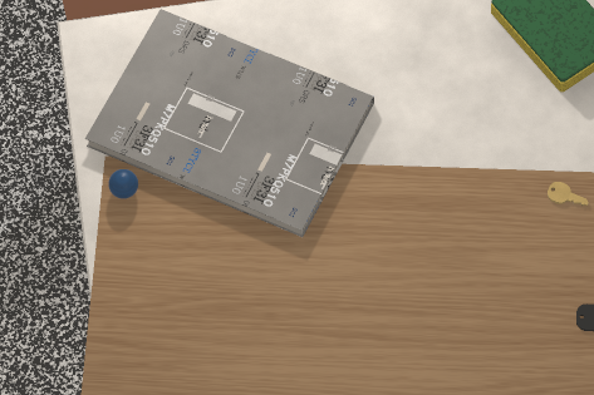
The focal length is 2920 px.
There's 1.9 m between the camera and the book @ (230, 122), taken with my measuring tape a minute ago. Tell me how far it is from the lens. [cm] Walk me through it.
Depth ≈ 190.0 cm (as stated)
There's nothing to calculate: the depth is 190.0 cm.
